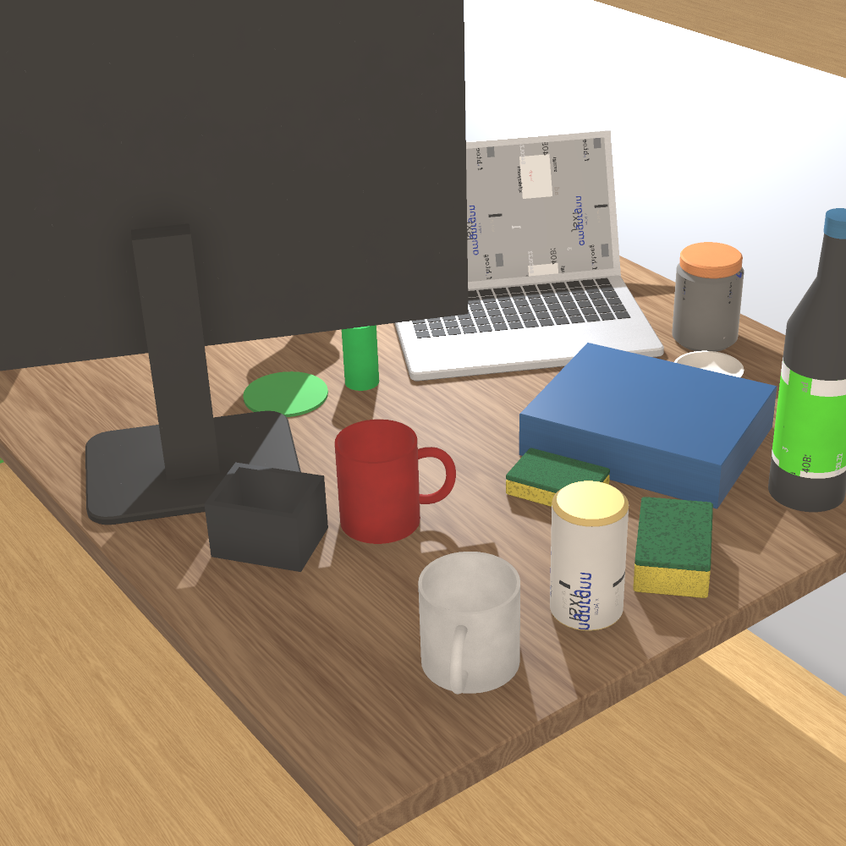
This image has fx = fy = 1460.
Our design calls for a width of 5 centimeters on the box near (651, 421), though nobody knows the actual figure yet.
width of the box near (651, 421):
23 centimeters
